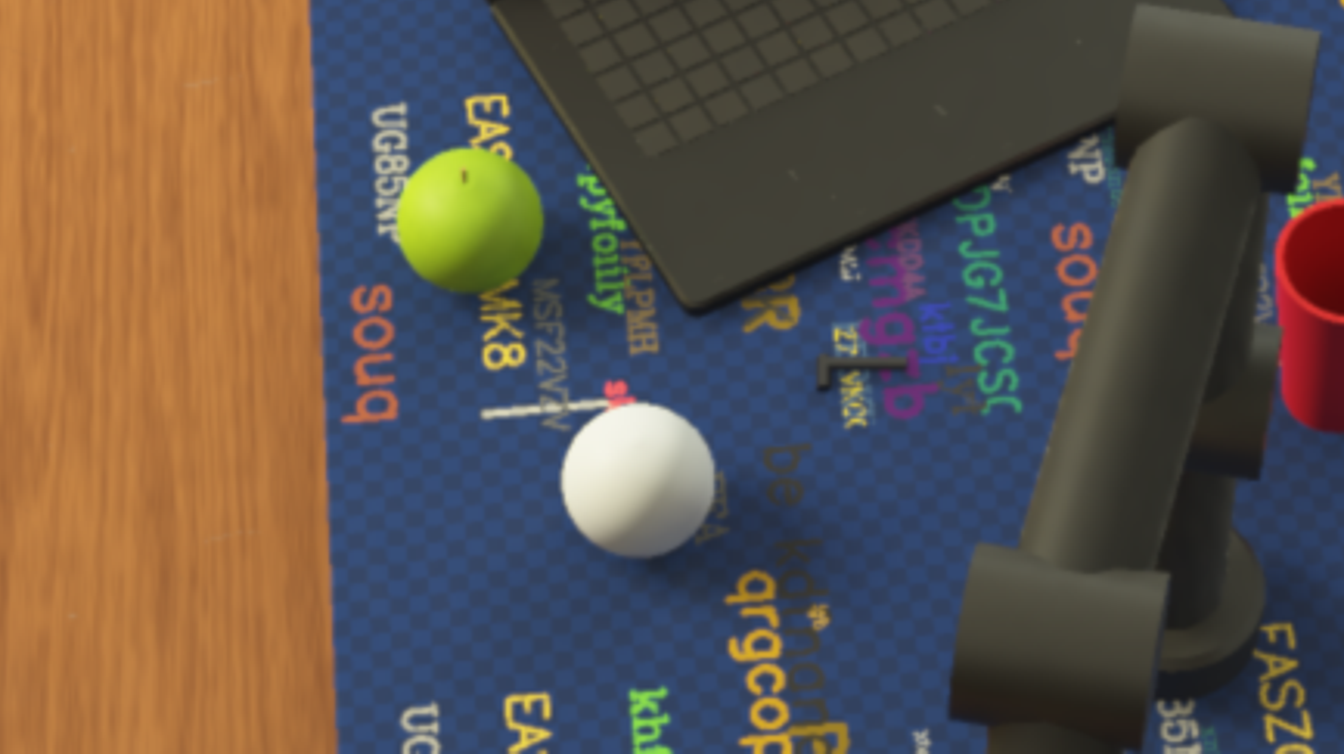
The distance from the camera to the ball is 197 centimeters.
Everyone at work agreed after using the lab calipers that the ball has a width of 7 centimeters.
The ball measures 7 centimeters across.
